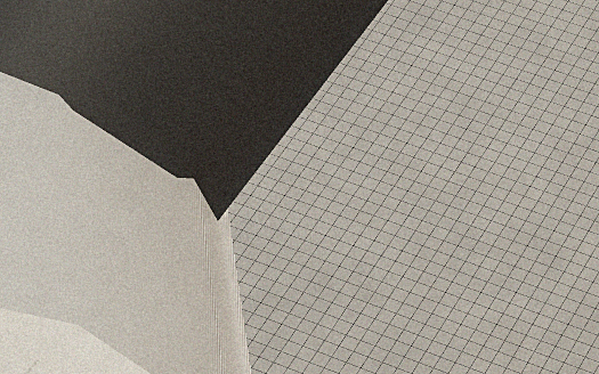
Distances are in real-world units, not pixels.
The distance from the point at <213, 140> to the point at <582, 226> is 1449 millimeters.
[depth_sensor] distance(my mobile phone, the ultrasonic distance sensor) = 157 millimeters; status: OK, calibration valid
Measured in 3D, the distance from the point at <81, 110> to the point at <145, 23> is 11 millimeters.
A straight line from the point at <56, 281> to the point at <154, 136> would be 31 millimeters long.
